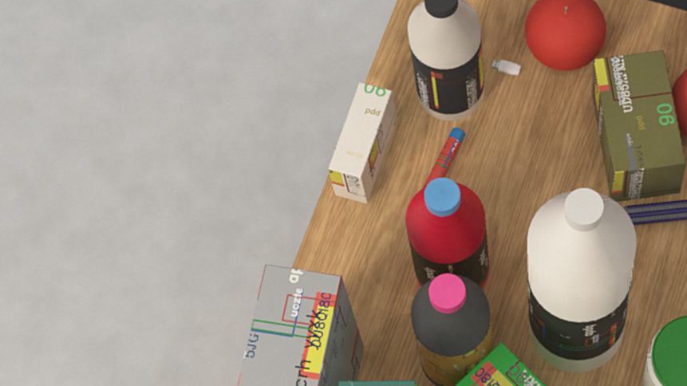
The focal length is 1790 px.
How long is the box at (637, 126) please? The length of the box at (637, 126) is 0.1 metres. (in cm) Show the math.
Physical size = 10.0 cm (your figure)
There's nothing to calculate: the length is 10.0 cm.
